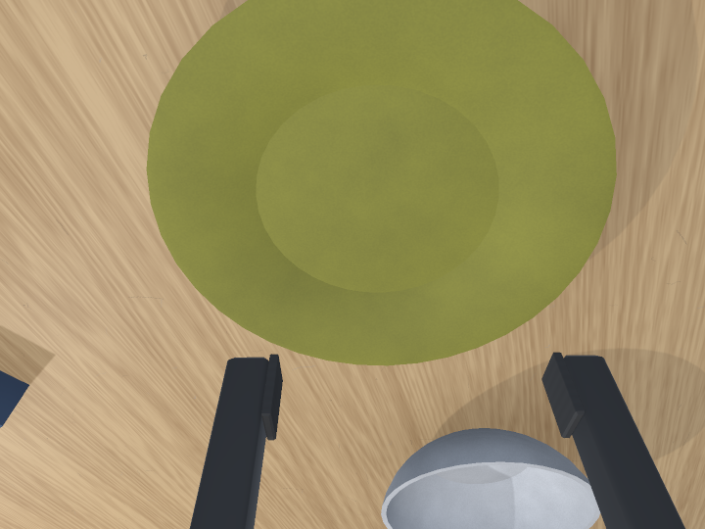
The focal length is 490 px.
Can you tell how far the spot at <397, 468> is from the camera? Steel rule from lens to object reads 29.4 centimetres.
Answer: 29.4 centimetres.
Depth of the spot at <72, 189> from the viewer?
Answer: 17.6 centimetres.
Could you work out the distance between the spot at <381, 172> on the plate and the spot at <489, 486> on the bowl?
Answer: 22.1 centimetres.
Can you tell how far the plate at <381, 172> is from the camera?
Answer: 16.2 centimetres.
